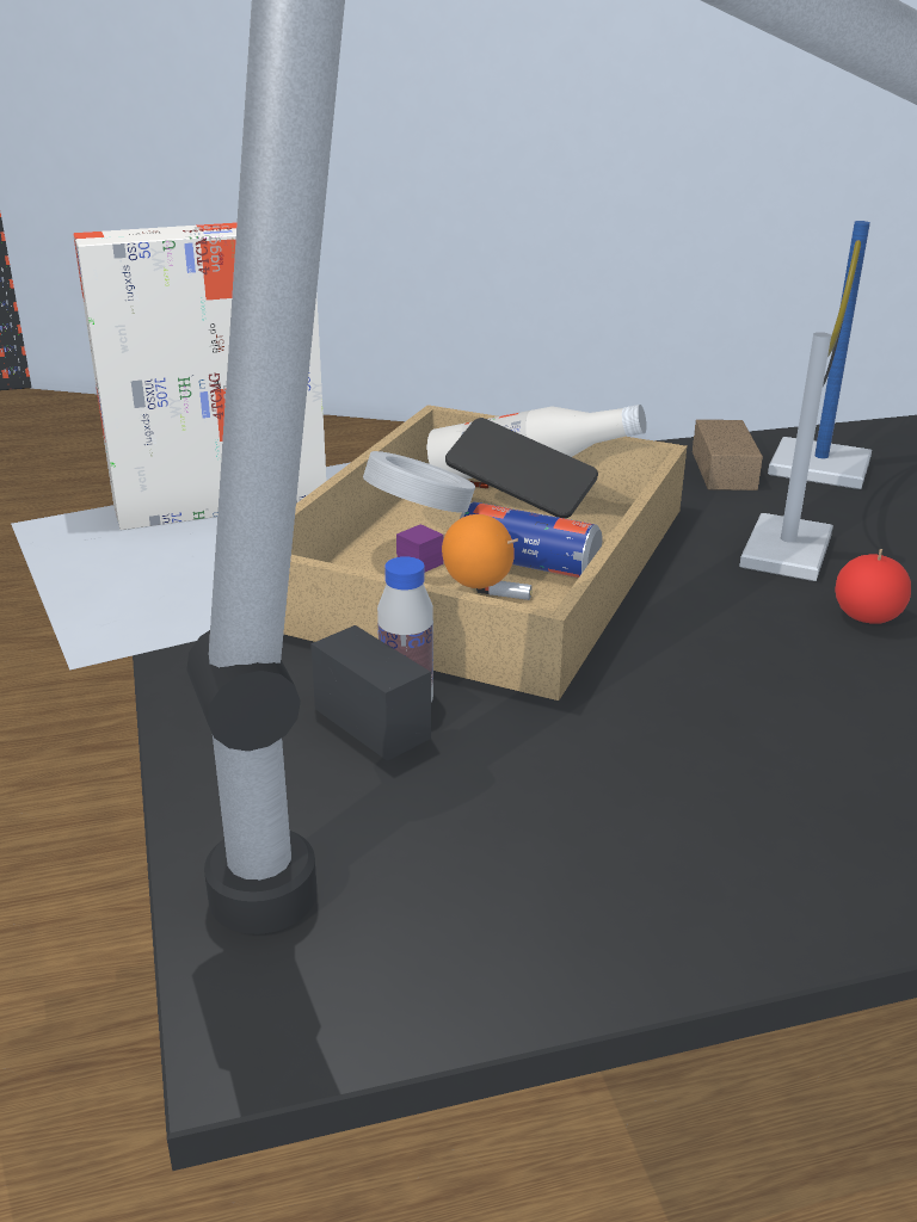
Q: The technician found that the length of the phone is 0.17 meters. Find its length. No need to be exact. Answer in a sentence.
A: I'll go with the given 0.17 meters.
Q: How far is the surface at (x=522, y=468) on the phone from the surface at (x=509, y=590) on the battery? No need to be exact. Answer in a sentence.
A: It comes to 0.17 meters.
